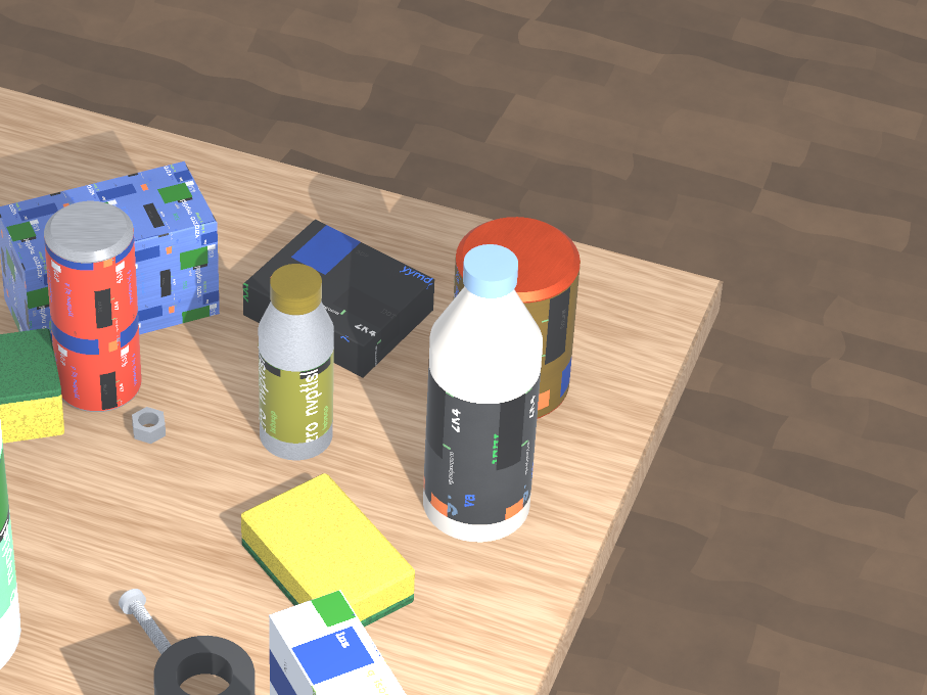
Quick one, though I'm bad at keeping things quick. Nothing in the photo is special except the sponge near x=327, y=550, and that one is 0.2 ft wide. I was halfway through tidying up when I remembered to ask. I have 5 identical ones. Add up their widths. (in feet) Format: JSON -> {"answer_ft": 1}
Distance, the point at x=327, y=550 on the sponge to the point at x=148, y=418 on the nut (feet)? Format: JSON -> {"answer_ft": 0.5}
